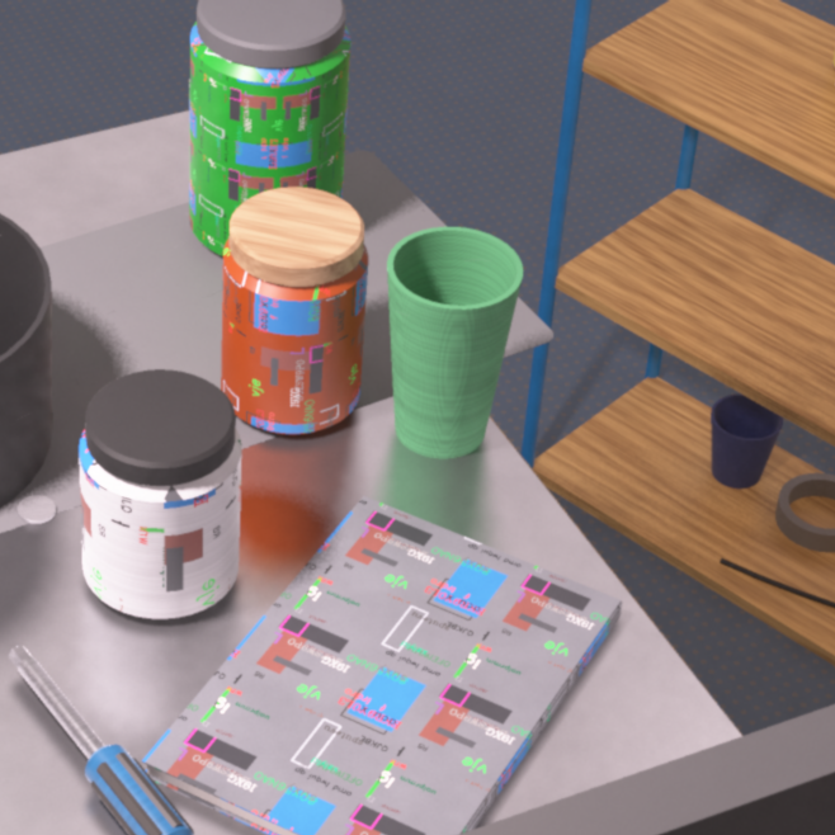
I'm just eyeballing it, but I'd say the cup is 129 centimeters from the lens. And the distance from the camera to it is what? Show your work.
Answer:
True span ~ 5.7 cm
Edge pixels: (391, 342), (505, 342)
Apparent span = 505 - 391 = 114 px
Focal length ~ 2550 px
Distance from the camera = focal length * true span / apparent span = 2550 * 5.7 / 114 = 127.5 cm
